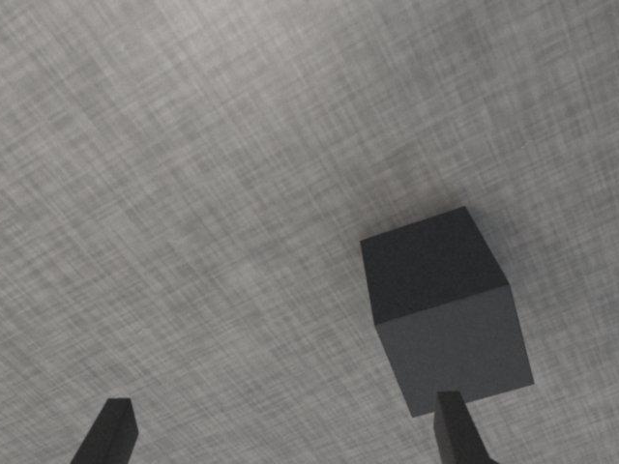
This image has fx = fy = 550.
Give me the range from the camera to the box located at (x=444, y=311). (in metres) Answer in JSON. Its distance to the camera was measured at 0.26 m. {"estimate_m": 0.26}
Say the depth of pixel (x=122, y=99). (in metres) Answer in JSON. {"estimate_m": 0.295}
